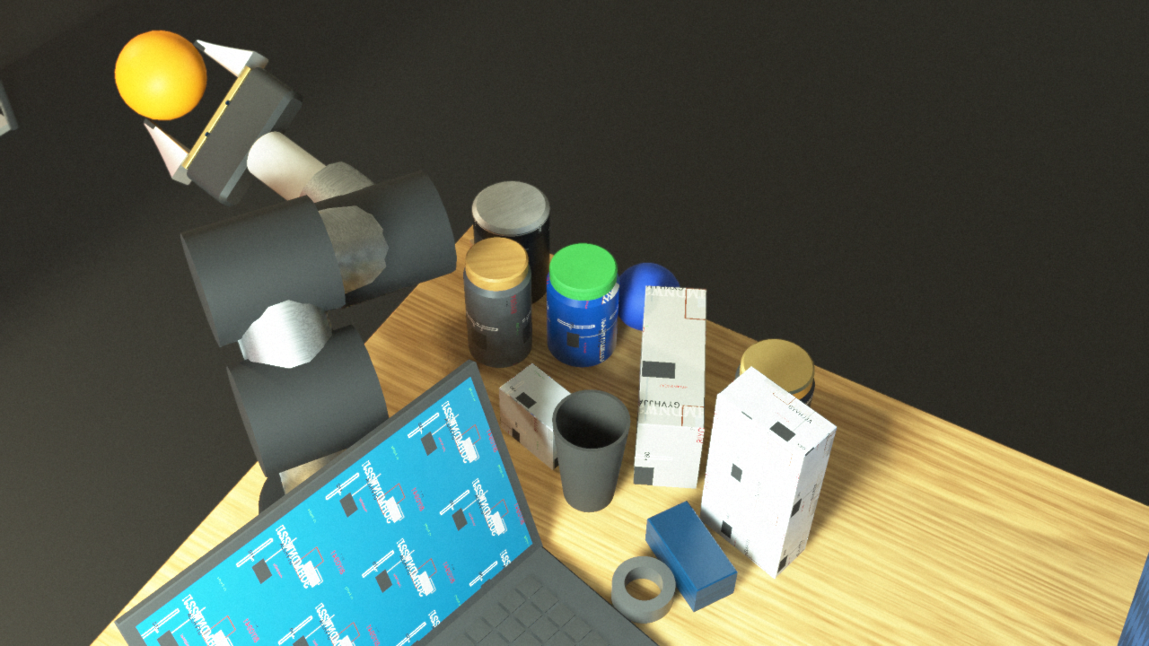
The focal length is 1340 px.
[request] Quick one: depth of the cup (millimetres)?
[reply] Close to 1162 mm.
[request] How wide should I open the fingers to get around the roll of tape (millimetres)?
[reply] Around 52 mm, I'd say.
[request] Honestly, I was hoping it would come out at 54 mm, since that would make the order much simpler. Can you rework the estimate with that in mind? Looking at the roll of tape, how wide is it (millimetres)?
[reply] 52 mm
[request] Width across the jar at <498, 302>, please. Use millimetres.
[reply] Around 60 mm, I'd say.
